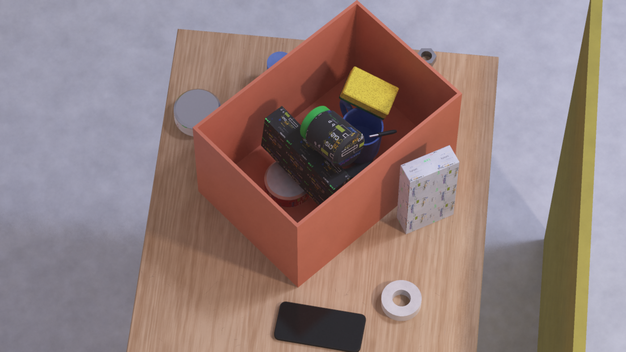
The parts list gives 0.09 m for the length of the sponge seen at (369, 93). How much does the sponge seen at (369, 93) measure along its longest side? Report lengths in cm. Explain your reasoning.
Physical span ≈ 9.0 cm (your figure)
So the length is 9.0 cm.
